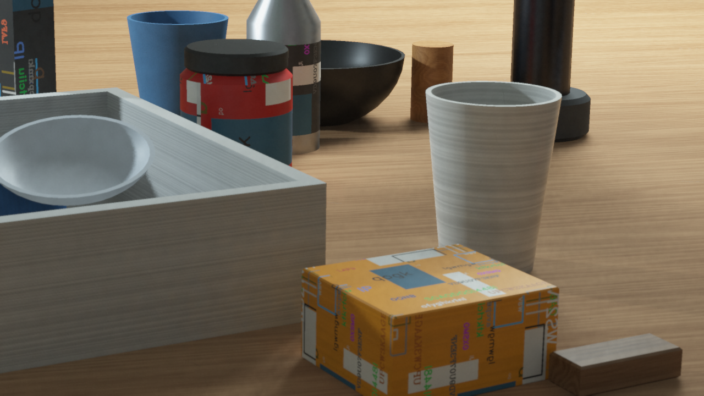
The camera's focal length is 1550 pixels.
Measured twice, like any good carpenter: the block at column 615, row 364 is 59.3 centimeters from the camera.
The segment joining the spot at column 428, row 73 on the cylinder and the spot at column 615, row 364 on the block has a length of 50.1 centimeters.
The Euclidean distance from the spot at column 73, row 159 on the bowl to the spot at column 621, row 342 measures 27.1 centimeters.
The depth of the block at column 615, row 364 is 59.3 centimeters.
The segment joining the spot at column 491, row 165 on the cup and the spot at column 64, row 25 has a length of 86.5 centimeters.
